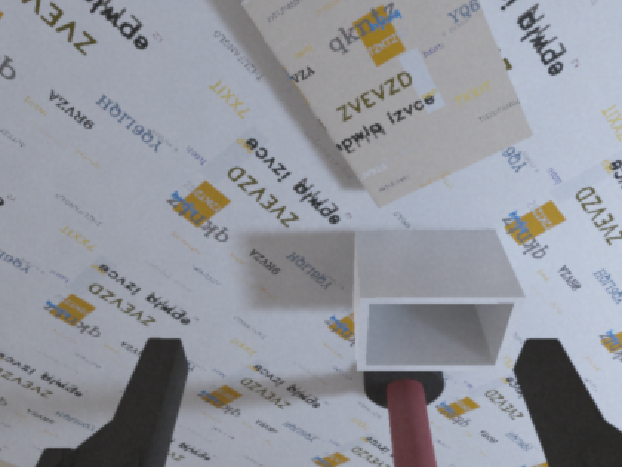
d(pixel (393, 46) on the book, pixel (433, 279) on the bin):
18cm
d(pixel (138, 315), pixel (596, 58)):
47cm
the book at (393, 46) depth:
29cm
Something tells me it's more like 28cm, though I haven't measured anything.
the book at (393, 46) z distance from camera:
29cm
